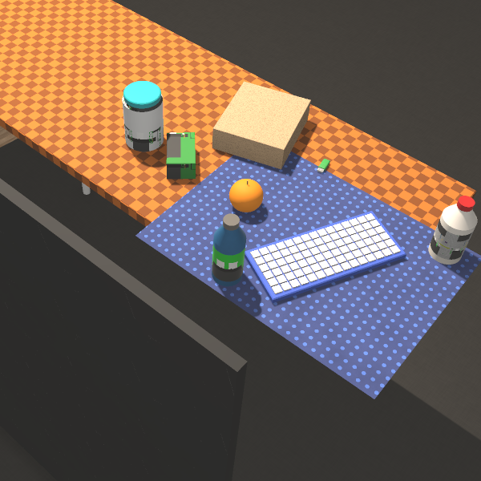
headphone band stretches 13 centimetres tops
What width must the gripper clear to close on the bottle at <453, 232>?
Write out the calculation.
Depth: about 139.5 cm
Opposite edges: (438, 223), (469, 236)
Span in the image = sqrt((469 - 438)^2 + (236 - 223)^2) = 34 px
Focal length: about 720 px
Physical span = depth * span in the image / focal length = 139.5 * 34 / 720 = 6.6 cm
